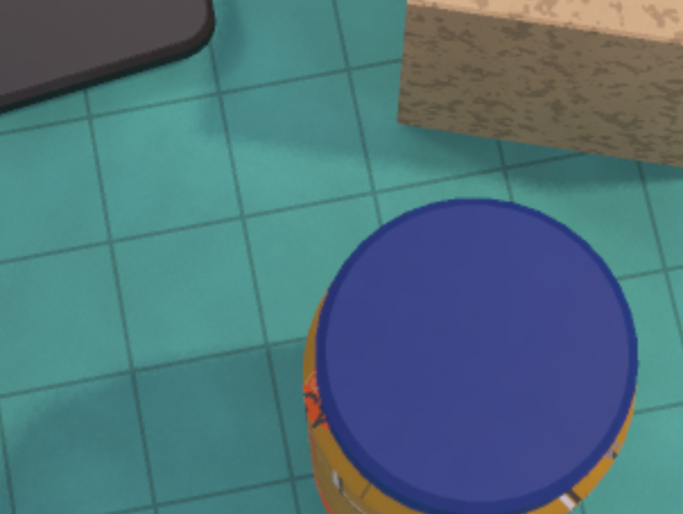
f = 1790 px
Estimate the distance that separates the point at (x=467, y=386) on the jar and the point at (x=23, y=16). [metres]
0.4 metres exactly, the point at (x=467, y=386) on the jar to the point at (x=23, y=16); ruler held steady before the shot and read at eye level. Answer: 0.4
